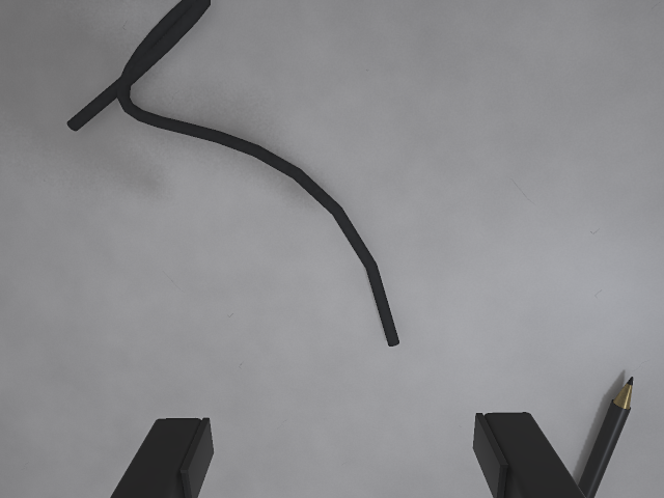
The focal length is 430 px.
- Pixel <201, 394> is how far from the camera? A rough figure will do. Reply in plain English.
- Along the camera's viewing axis, pixel <201, 394> is 26 cm out.
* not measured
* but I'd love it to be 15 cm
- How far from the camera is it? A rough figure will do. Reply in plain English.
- The range from the camera to pixel <201, 394> is 26 cm.
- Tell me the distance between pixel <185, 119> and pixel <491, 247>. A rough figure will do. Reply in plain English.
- As the crow flies, pixel <185, 119> to pixel <491, 247> is 17 cm.
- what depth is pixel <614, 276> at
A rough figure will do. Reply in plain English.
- The scene depth at pixel <614, 276> is 20 cm.
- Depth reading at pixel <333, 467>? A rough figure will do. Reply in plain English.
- The range from the camera to pixel <333, 467> is 25 cm.
